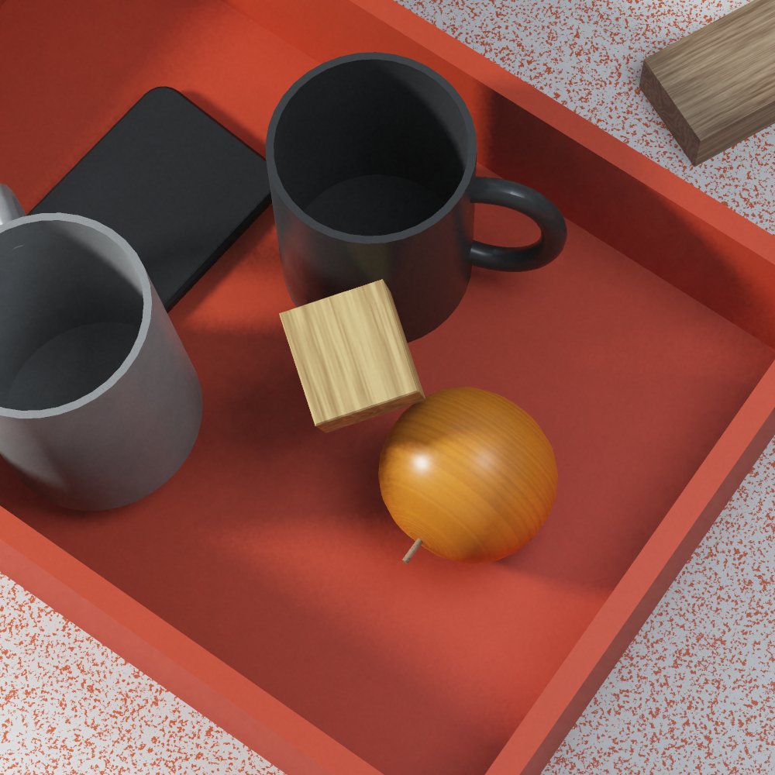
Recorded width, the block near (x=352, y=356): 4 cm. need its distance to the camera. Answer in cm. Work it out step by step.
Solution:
Actual size: about 4.0 cm, as given
Opposite edges: (298, 374), (405, 339)
Apparent size = sqrt((405 - 298)^2 + (374 - 339)^2) = 113 px
Focal length: about 2470 px
Depth = focal length * actual size / apparent size = 2470 * 4.0 / 113 = 87.4 cm
